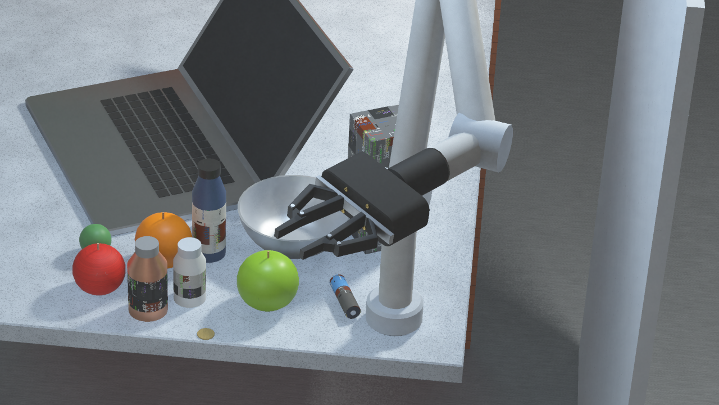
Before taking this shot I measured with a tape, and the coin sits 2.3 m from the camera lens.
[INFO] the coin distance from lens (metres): 2.3
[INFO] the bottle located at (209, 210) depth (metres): 2.4
